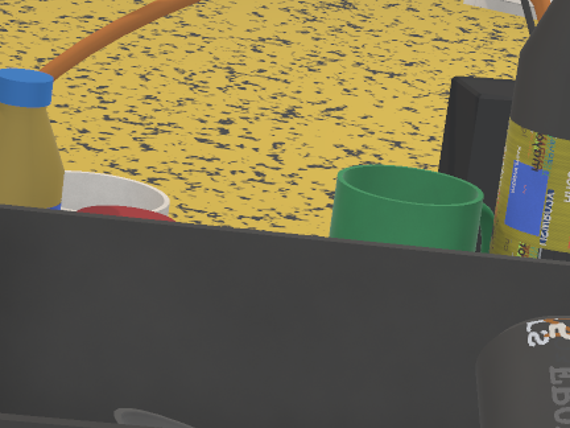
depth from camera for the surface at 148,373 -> 1.37 meters
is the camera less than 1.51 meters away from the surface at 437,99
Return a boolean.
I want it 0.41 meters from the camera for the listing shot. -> false
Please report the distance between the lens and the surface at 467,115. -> 1.75 meters
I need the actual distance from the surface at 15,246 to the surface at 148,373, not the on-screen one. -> 0.09 meters
